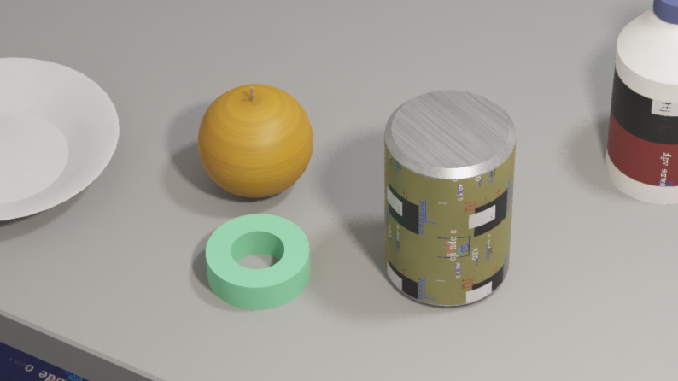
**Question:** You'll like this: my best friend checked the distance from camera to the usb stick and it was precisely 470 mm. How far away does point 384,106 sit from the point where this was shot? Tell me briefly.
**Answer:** About 1373 mm.

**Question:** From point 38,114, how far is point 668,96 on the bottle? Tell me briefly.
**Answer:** Around 405 mm.

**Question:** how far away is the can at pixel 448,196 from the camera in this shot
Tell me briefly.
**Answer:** The can at pixel 448,196 sits about 1177 mm away.

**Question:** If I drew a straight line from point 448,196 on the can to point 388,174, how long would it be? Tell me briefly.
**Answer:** About 42 mm apart.

